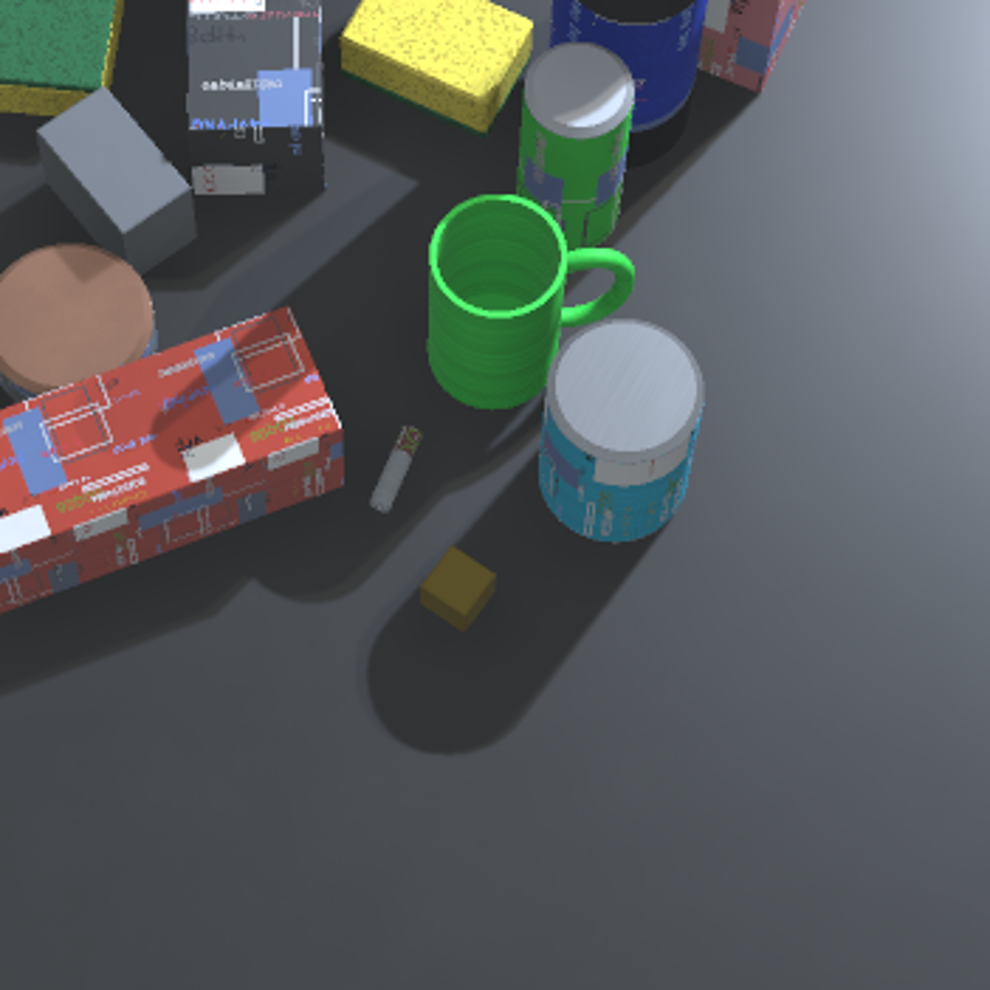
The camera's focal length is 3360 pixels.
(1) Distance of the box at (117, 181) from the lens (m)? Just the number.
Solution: 1.68
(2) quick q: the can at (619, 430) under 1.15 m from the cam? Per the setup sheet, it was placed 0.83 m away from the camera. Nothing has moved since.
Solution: yes
